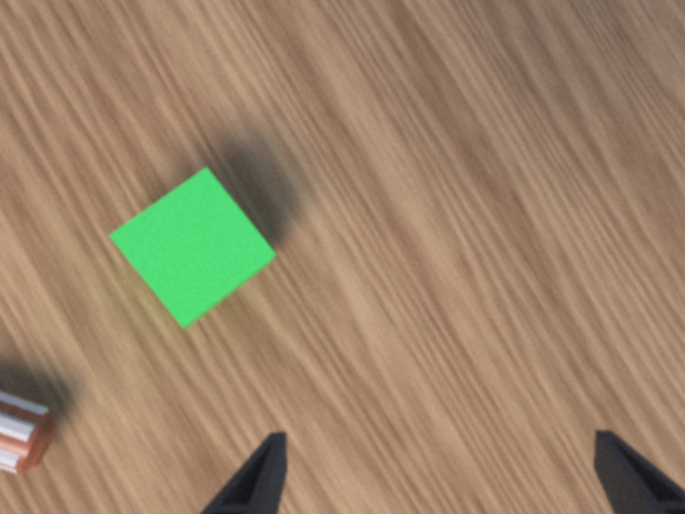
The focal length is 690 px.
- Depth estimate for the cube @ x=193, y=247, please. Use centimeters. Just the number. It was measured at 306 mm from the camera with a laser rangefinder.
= 30.6
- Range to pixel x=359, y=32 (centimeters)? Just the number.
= 38.4
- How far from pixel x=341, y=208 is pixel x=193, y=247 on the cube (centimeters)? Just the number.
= 9.4
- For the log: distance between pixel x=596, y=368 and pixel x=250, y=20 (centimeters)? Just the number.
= 27.5
